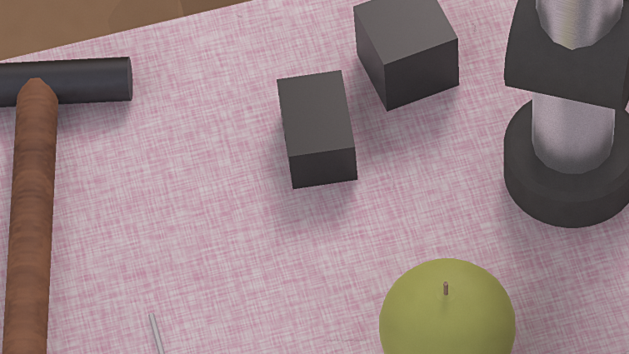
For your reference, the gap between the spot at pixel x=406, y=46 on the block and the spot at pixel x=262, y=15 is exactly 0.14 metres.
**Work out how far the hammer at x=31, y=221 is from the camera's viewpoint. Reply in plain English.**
It's 1.74 metres away.

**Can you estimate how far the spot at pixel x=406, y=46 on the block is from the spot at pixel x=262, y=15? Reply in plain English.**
You said it's 0.14 metres.

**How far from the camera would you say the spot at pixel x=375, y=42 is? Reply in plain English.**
1.77 metres from the camera.

